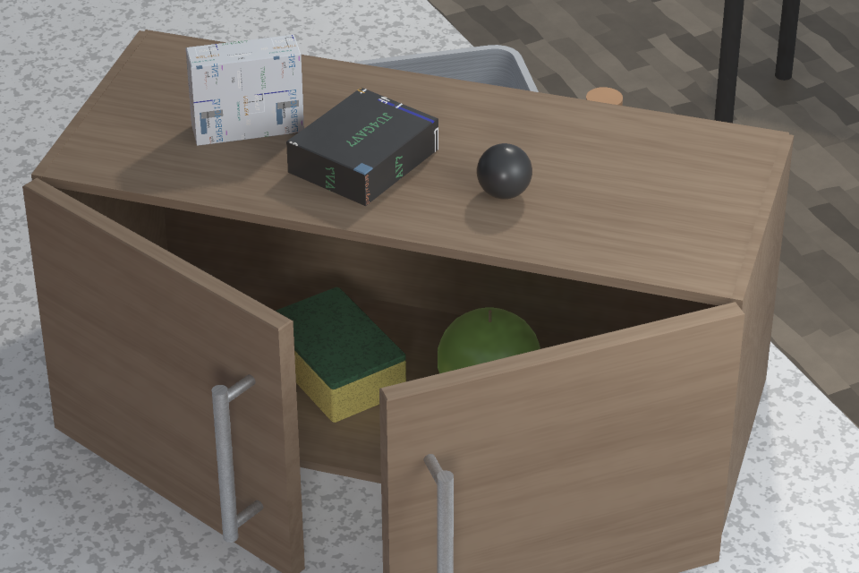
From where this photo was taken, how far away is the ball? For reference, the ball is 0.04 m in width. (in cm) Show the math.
Real size ≈ 4.0 cm, as given
Edge pixels: (477, 171), (531, 171)
Size in the image = 531 - 477 = 54 px
Focal length ≈ 2320 px
Distance from the camera = focal length * real size / size in the image = 2320 * 4.0 / 54 = 171.9 cm
